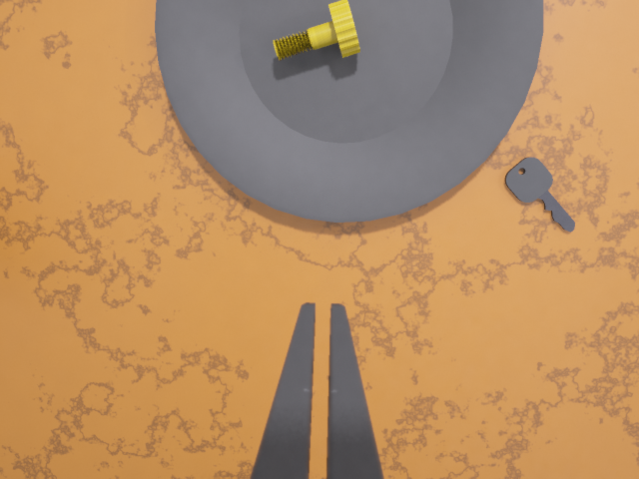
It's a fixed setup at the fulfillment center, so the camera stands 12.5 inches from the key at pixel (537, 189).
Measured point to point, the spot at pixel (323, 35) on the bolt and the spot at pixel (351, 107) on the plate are 1.8 inches apart.
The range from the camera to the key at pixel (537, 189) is 12.5 inches.
